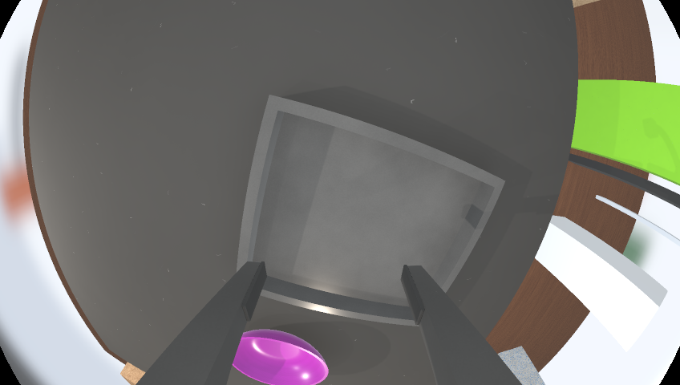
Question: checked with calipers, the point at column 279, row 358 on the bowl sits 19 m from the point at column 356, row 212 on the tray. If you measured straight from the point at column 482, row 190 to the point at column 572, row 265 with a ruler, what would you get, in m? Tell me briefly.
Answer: ~1.435 m

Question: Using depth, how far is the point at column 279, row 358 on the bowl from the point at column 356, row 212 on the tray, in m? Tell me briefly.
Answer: 19 m can't be right. It looks like about 0.212 m.

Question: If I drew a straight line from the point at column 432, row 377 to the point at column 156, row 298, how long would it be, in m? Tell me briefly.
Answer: They're about 0.401 m apart.

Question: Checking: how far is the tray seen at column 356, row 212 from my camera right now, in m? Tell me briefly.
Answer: Roughly 0.163 m from the viewpoint.

